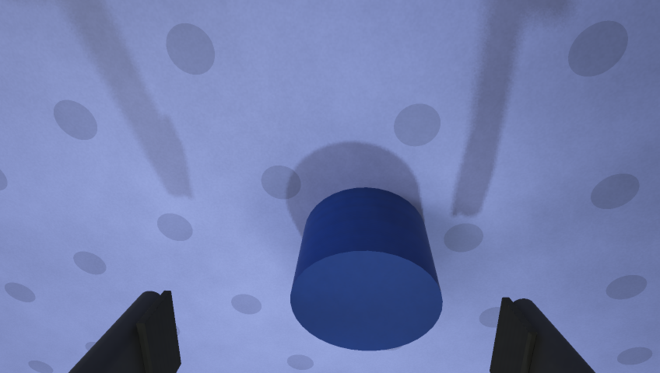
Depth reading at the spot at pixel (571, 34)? About 8.8 centimetres
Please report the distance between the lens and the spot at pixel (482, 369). About 16.8 centimetres
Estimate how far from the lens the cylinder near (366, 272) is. About 9.6 centimetres
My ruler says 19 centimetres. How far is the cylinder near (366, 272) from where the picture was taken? 19 centimetres
